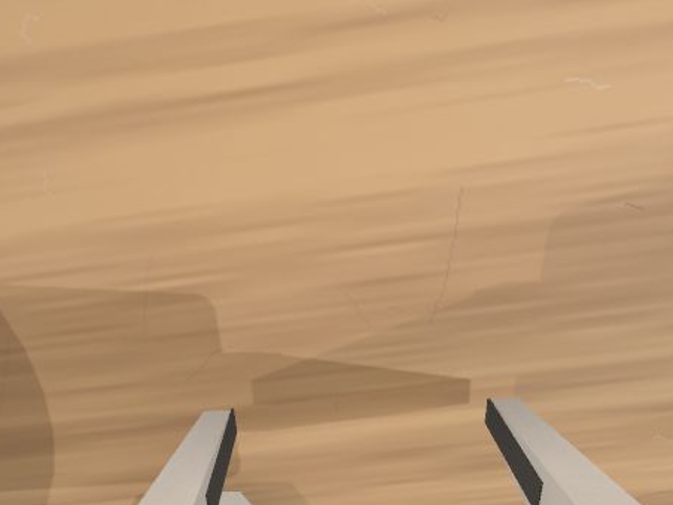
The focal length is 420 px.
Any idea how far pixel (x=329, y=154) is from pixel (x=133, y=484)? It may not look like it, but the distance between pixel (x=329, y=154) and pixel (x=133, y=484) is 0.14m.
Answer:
0.14m
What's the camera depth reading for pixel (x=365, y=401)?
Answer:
Roughly 0.143m
